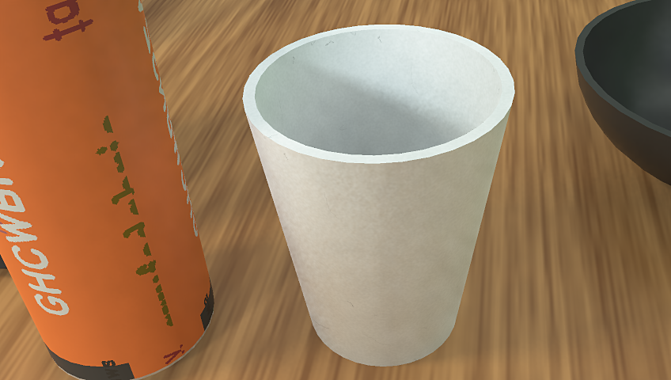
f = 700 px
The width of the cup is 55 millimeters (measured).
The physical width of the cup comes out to 55 millimeters.
